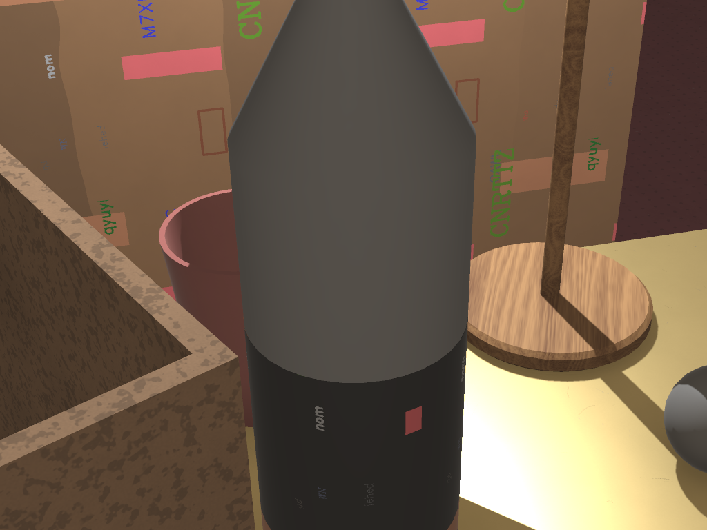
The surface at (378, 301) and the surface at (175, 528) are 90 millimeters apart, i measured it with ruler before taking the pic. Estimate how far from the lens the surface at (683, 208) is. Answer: 1802 millimeters.
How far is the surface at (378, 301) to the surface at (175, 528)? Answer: 90 millimeters.
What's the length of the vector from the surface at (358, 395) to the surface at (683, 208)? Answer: 1568 millimeters.
